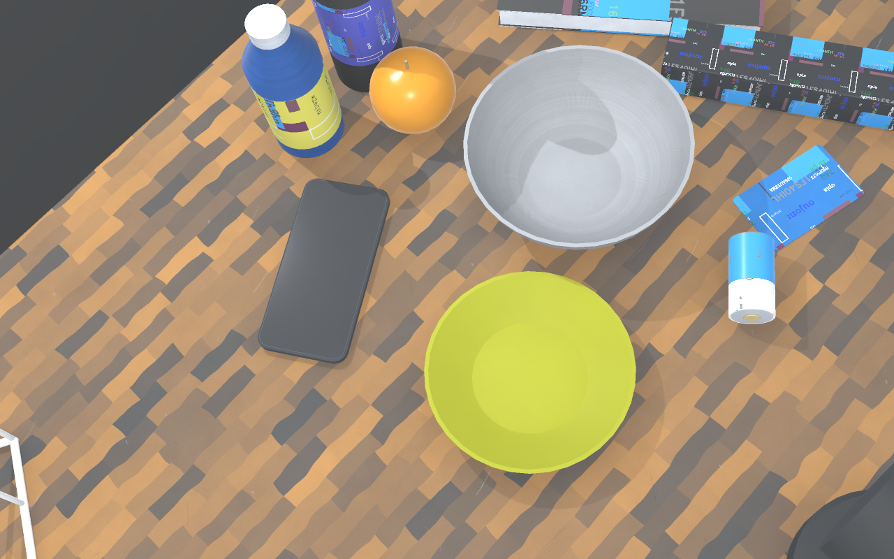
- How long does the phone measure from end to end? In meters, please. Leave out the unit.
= 0.147
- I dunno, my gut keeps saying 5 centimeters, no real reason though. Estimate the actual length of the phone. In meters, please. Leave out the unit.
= 0.147
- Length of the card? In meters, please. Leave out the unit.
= 0.085
